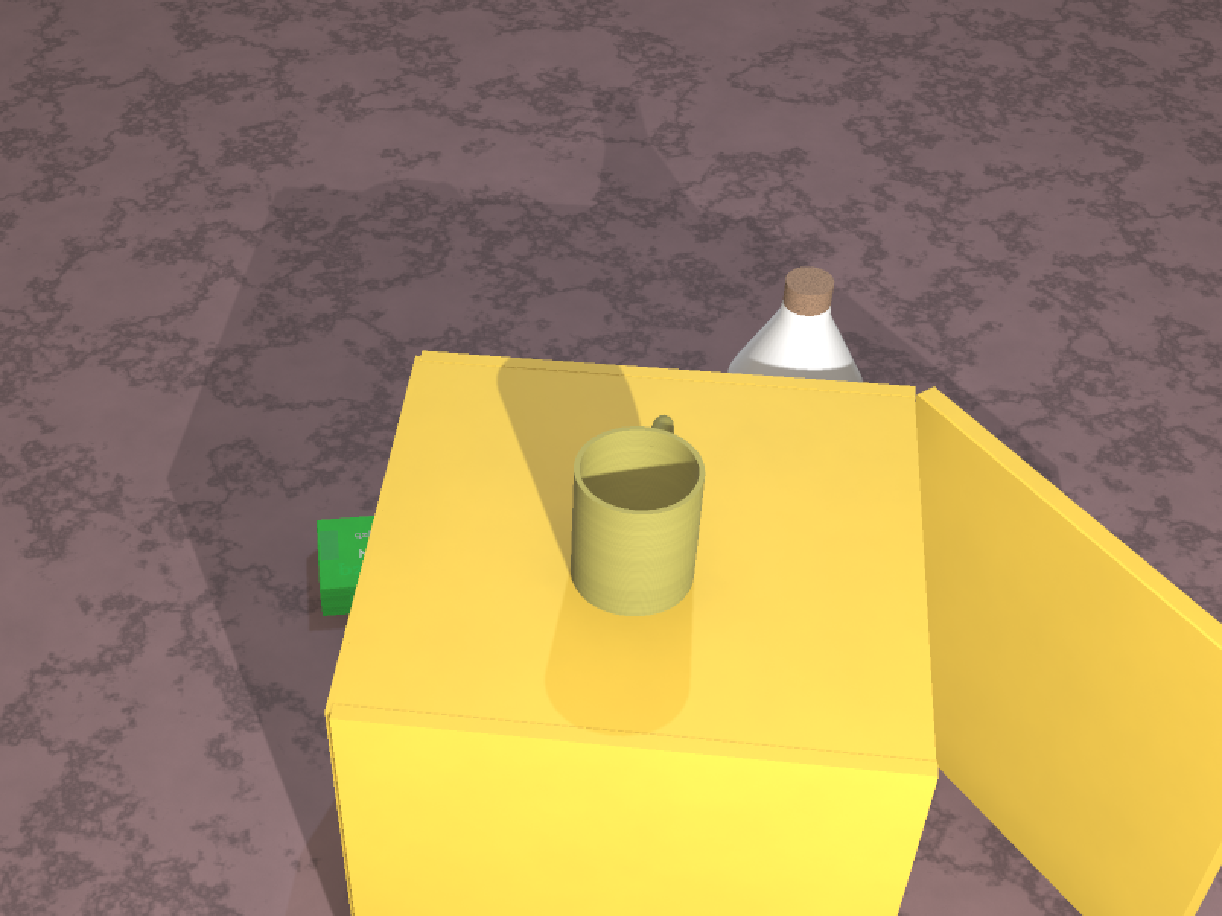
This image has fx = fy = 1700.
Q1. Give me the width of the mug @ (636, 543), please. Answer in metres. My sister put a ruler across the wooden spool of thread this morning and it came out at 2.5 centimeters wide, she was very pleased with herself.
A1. 0.065 meters

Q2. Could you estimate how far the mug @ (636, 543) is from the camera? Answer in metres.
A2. 0.878 meters

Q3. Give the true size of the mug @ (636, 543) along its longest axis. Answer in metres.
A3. 0.101 meters

